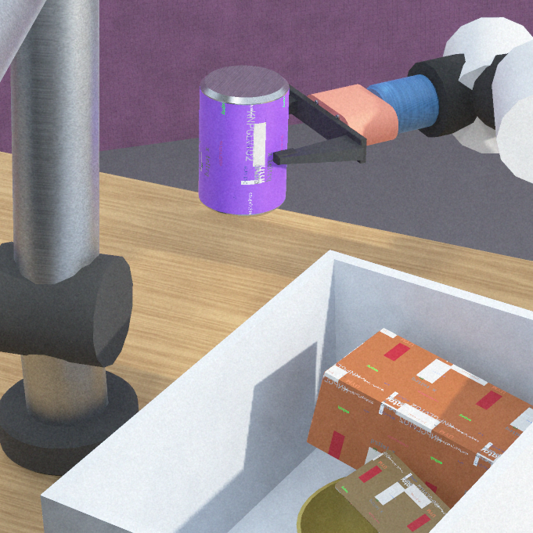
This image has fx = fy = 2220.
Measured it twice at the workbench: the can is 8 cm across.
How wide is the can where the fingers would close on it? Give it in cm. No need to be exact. 8 cm
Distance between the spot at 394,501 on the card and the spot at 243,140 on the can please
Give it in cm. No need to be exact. 38 cm
